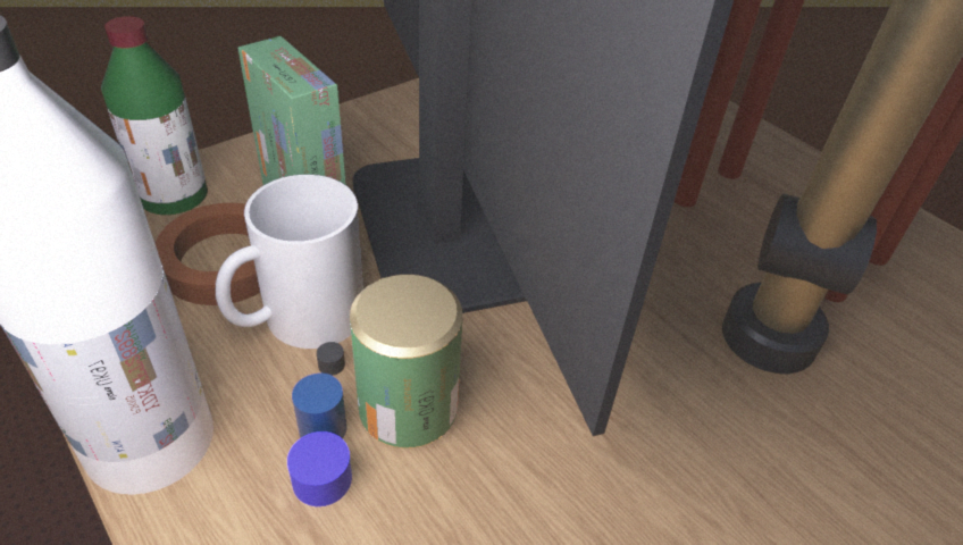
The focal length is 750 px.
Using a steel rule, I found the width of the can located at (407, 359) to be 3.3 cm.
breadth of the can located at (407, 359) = 3.3 cm
